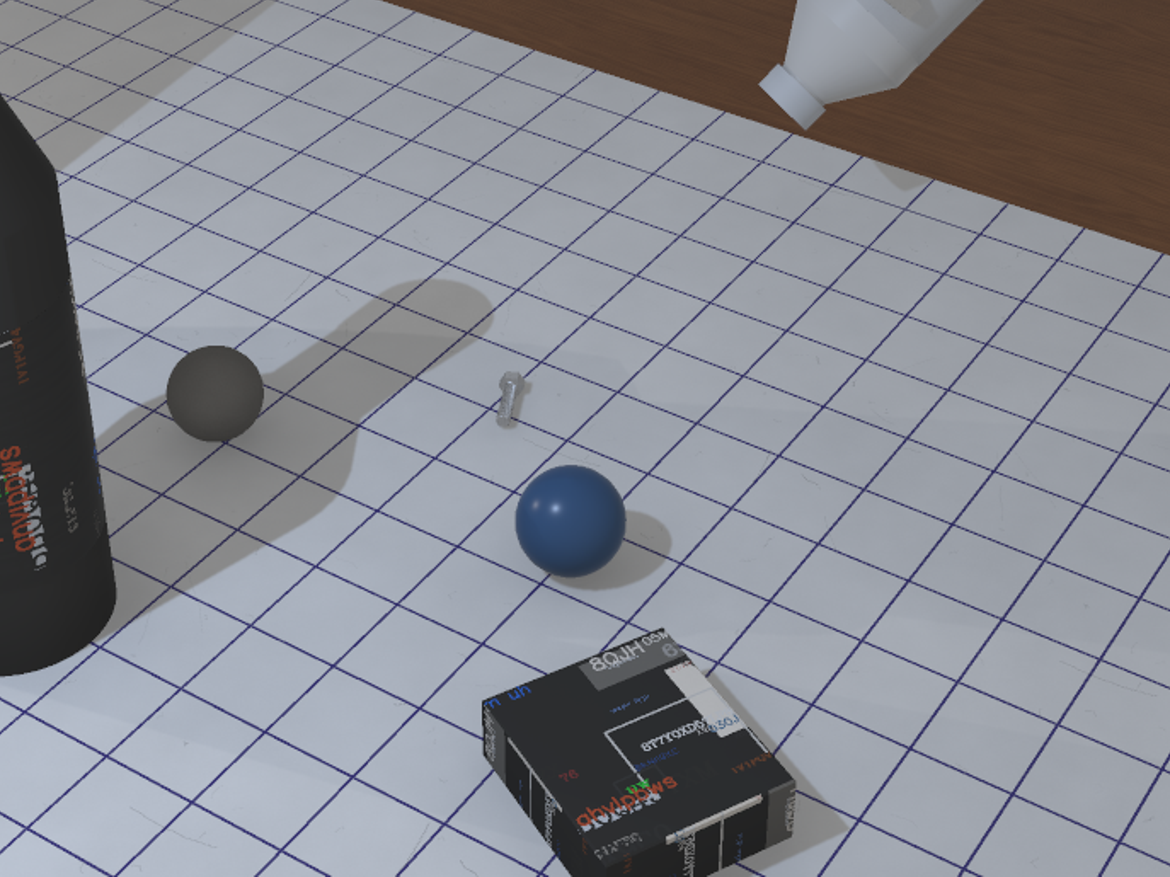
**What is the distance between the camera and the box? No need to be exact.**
Depth: 77 centimetres.

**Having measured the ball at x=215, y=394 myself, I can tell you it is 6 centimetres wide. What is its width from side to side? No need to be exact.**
From what you told me, 6 centimetres.

